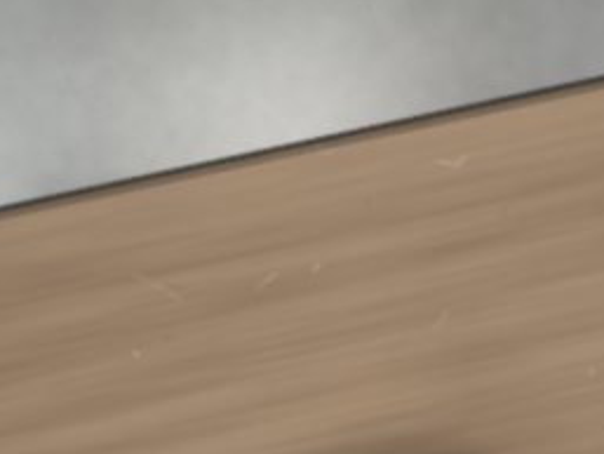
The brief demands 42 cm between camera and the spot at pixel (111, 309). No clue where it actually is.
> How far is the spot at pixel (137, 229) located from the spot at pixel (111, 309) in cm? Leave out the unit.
2.6
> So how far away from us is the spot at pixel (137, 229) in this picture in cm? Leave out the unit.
20.6
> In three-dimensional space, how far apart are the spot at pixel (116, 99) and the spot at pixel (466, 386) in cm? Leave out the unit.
72.4
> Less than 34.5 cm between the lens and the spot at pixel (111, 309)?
yes
